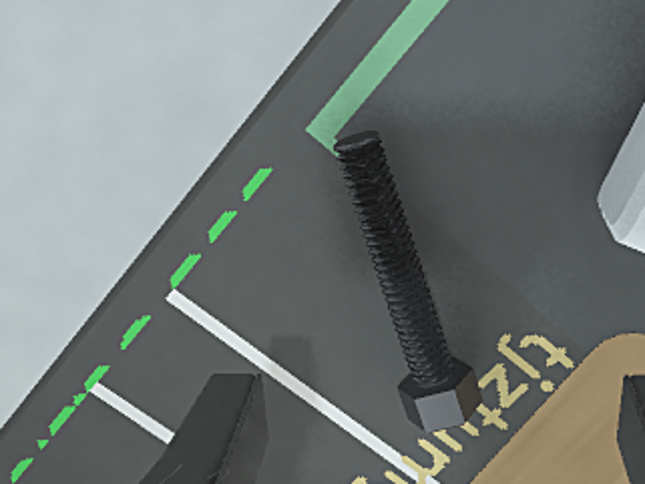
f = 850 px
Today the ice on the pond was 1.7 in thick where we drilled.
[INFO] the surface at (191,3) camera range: 32 in
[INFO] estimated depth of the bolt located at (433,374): 7 in
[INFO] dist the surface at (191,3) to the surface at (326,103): 27 in
